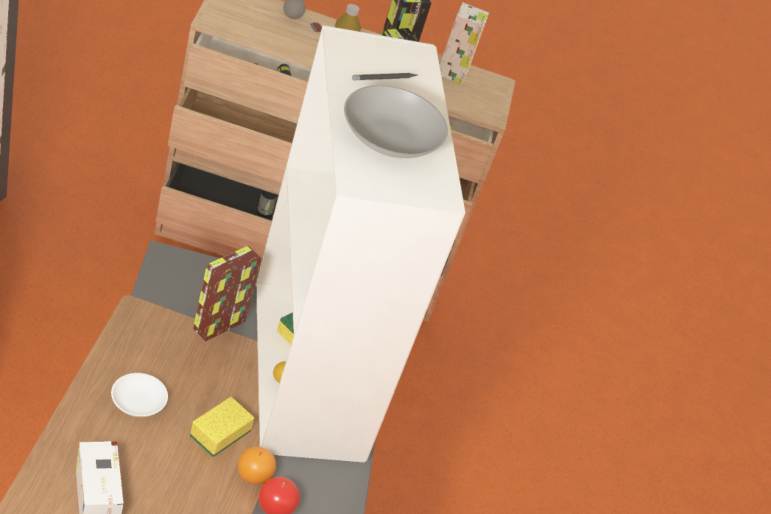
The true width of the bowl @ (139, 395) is 0.1 metres.
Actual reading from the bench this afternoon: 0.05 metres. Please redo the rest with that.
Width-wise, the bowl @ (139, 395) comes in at 0.05 metres.
